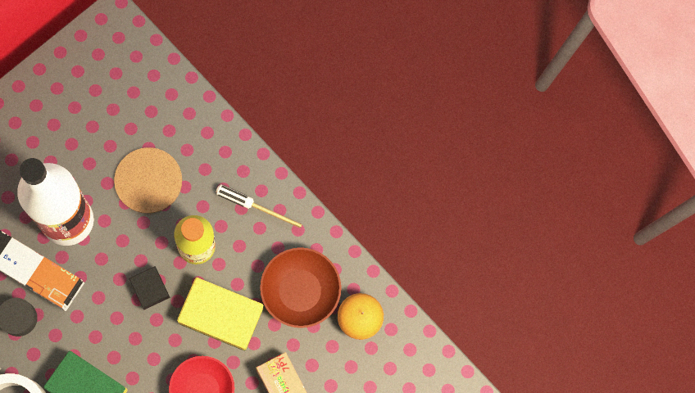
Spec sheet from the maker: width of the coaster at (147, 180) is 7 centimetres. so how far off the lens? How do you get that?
Physical size ≈ 7.0 cm (your figure)
Edges: (124, 204), (171, 157)
Size in the image = √((171 - 124)² + (204 - 157)²) = 66 px
Focal length ≈ 1260 px
Distance from the camera = focal length × physical size / size in the image = 1260 × 7.0 / 66 = 133.6 cm
